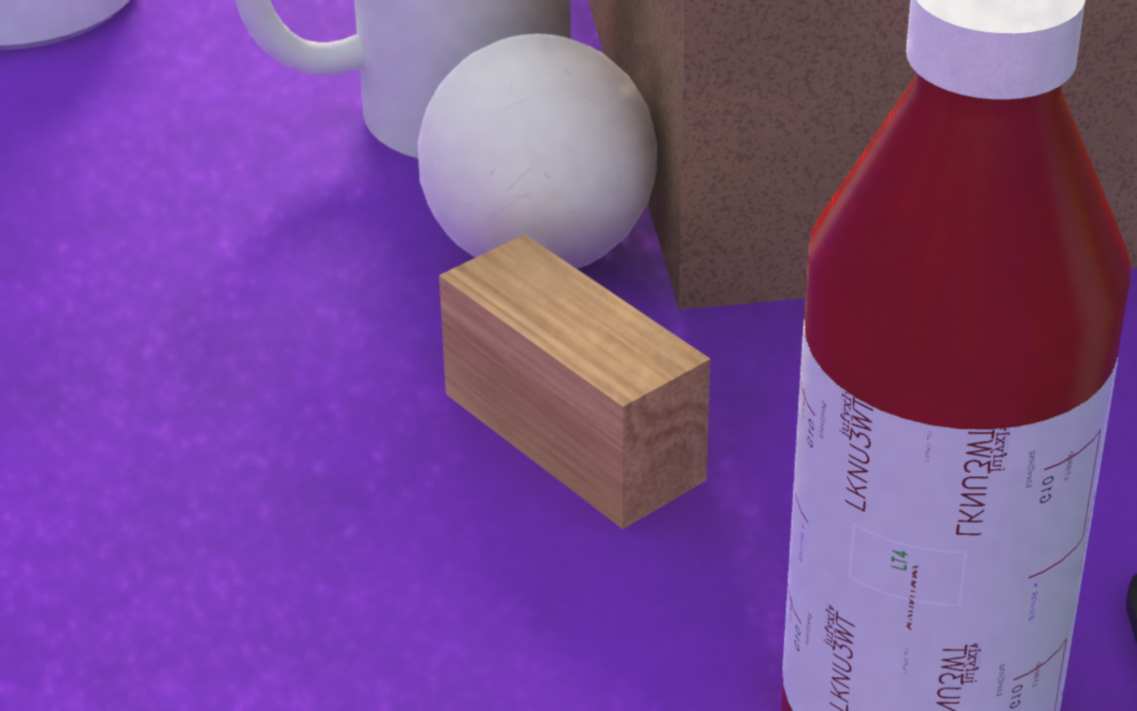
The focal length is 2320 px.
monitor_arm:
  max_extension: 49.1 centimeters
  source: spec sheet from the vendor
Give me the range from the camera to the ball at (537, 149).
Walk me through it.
Actual size ≈ 6.5 cm
Edges: (419, 136), (657, 161)
Size in the image = sqrt((657 - 419)^2 + (161 - 136)^2) = 239 px
Distance from the camera = focal length * actual size / size in the image = 2320 * 6.5 / 239 = 63.1 cm
